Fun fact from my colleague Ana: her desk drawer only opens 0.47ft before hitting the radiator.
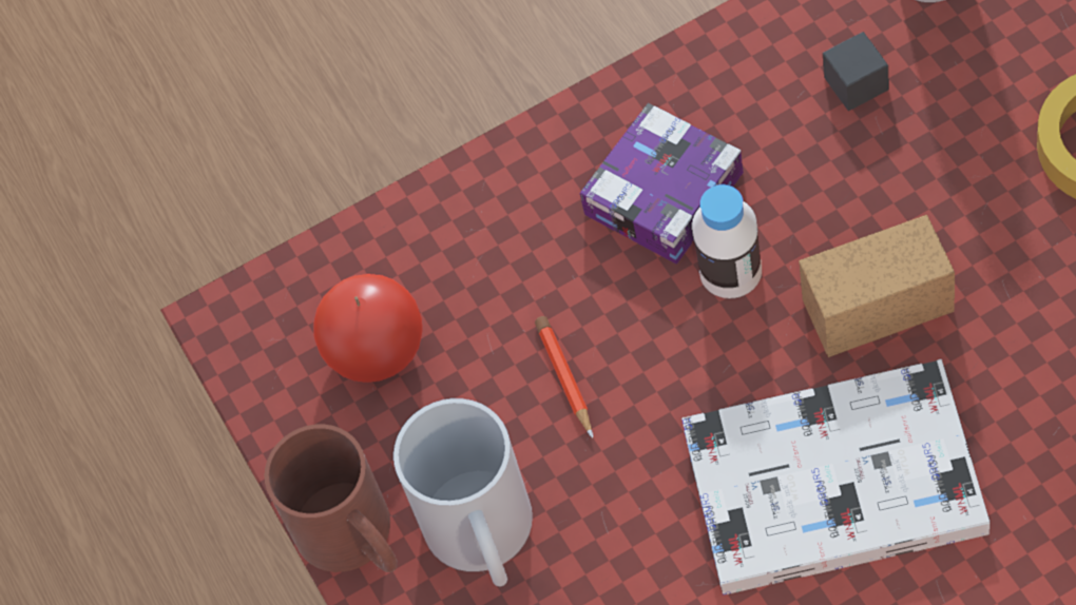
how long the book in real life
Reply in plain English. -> Maybe 0.6ft.
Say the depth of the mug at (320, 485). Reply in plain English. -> Maybe 6.2ft.
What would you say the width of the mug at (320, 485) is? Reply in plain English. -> roughly 0.2ft
